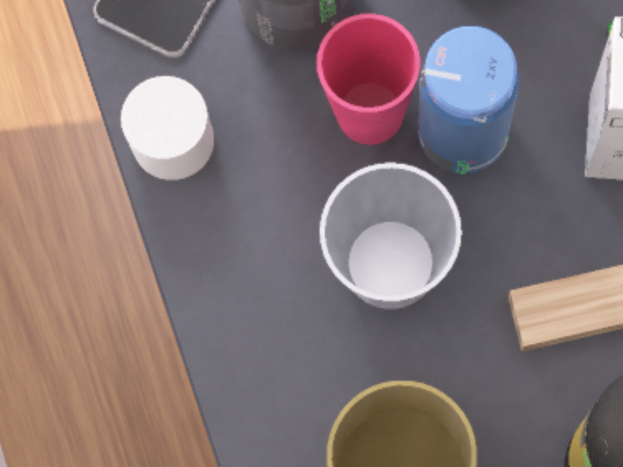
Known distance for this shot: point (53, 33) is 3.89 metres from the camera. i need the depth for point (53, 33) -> 3.89 metres.
